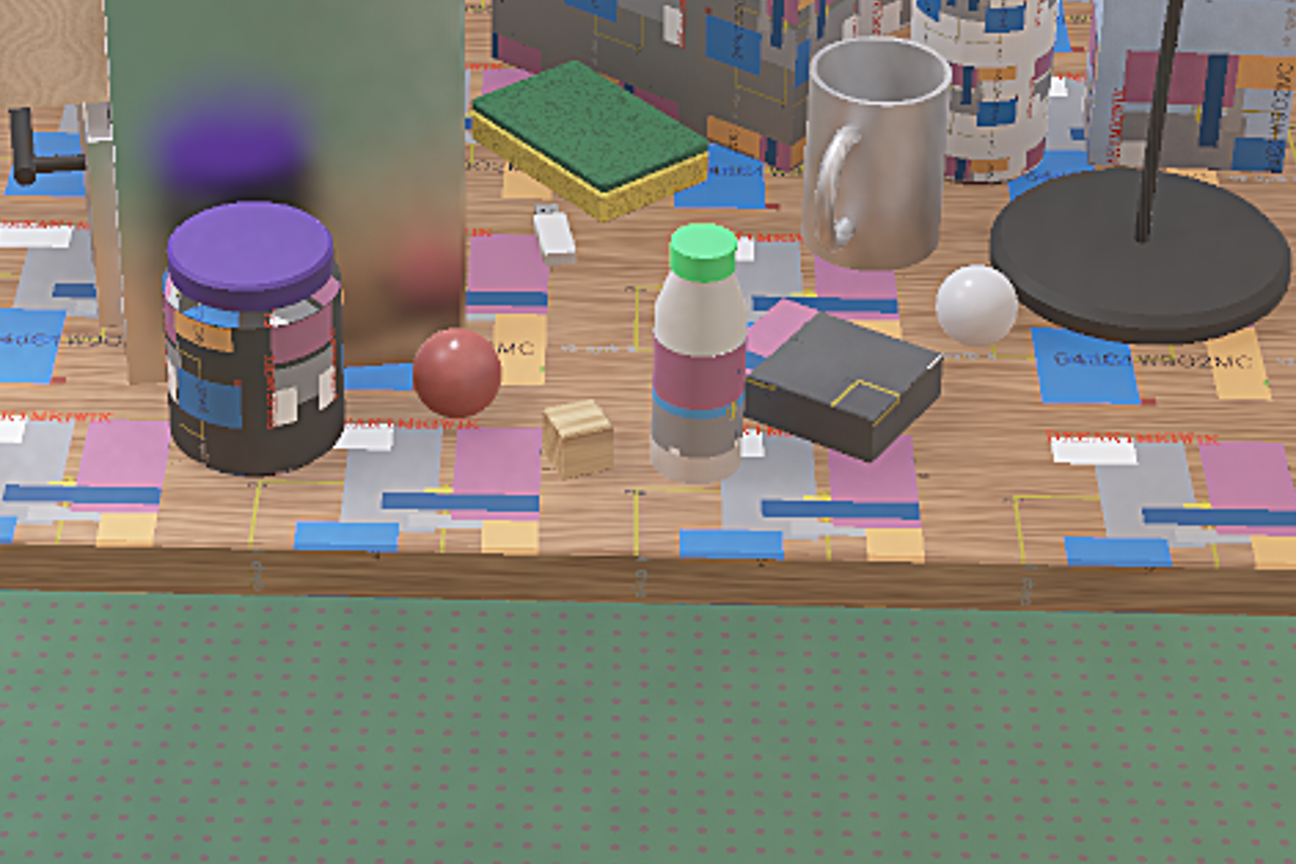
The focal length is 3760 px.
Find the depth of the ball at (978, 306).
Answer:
1.82 m
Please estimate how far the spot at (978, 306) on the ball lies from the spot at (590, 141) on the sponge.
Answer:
0.25 m
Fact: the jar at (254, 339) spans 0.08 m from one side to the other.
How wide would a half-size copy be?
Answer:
0.04 m
